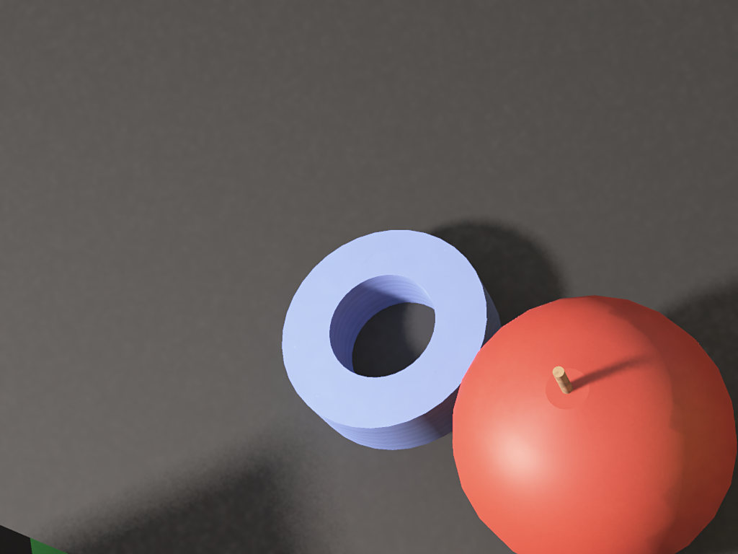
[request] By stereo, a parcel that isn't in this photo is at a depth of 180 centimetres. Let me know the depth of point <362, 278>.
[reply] 33 centimetres
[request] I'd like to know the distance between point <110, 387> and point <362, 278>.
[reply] 10 centimetres
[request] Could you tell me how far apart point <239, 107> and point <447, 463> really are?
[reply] 16 centimetres
